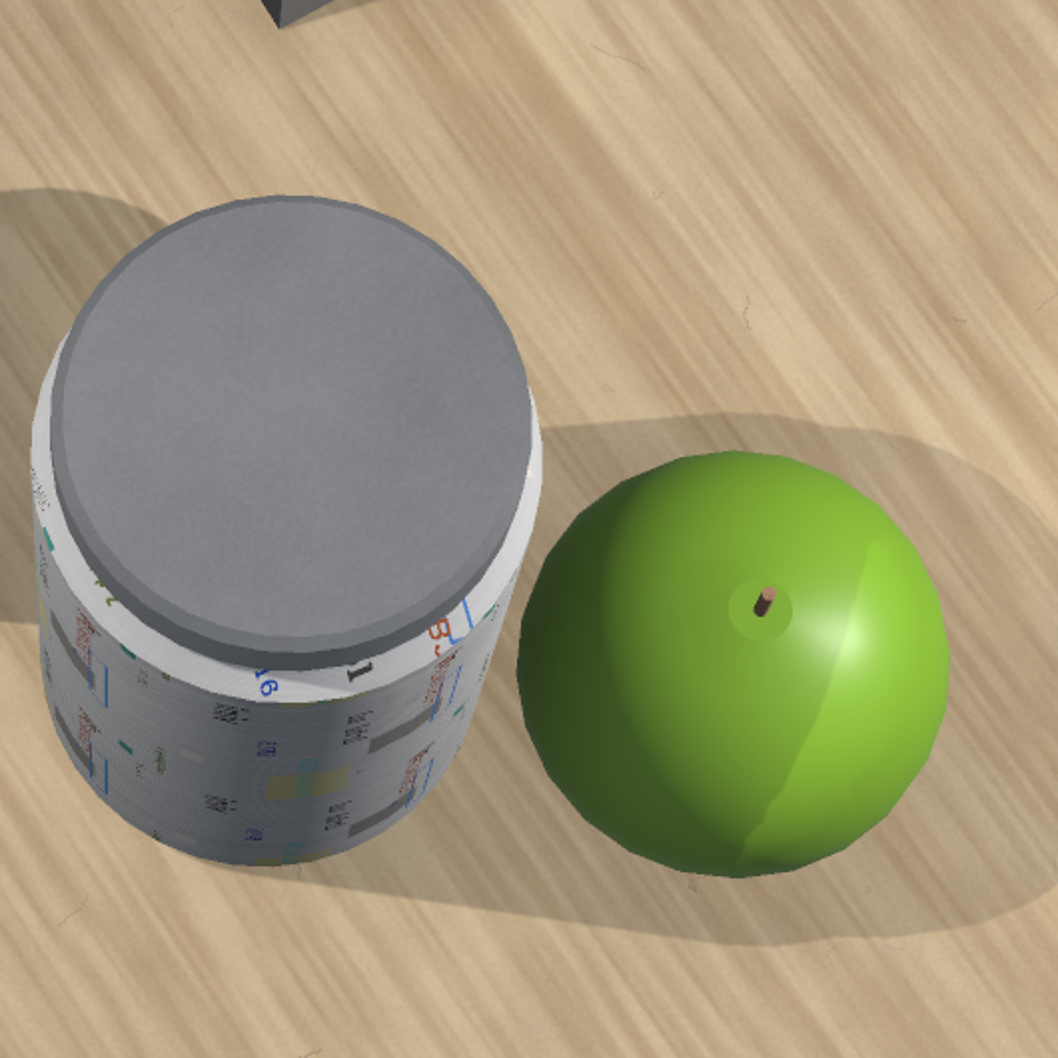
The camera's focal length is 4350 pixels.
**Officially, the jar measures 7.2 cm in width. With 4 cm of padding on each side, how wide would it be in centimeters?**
15.2

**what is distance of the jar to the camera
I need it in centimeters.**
61.6

